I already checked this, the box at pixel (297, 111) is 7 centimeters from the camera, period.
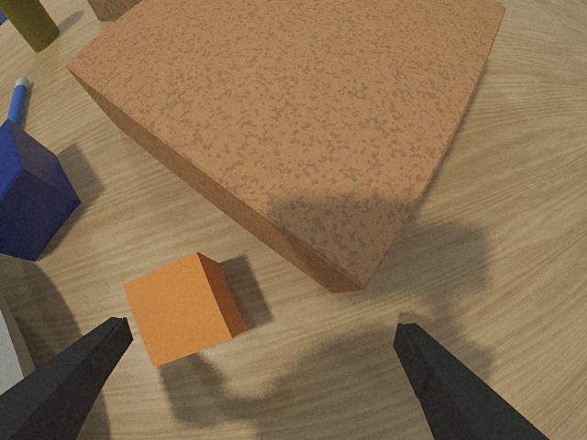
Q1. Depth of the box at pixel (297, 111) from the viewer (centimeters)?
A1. 7 centimeters from the camera.

